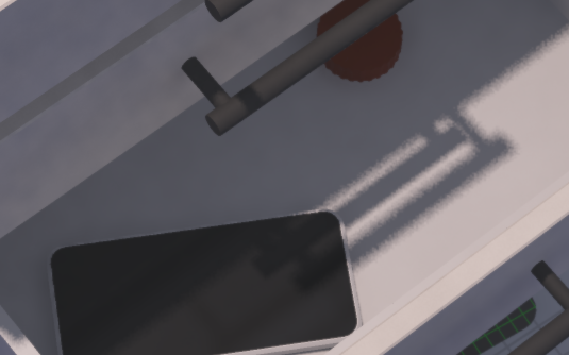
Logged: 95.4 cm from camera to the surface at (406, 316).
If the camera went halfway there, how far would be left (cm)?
47.7 cm
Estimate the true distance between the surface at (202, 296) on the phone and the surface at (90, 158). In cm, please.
~10.3 cm
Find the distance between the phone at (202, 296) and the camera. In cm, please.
~102.6 cm
